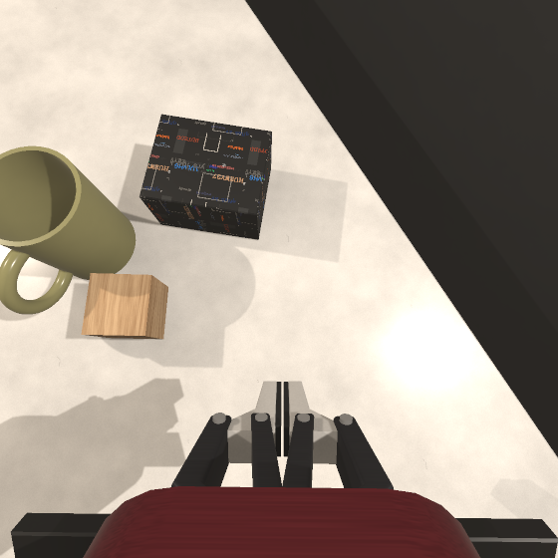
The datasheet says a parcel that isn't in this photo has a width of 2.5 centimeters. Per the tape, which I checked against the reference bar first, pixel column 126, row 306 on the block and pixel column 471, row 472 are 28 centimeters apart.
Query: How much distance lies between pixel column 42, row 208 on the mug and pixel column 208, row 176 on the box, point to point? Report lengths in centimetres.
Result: 12.8 centimeters
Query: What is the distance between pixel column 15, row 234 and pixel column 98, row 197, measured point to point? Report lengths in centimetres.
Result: 6.2 centimeters
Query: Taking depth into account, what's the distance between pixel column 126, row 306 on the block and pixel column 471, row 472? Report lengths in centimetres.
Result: 28 centimeters
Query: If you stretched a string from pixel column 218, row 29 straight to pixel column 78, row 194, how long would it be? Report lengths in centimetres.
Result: 24.7 centimeters
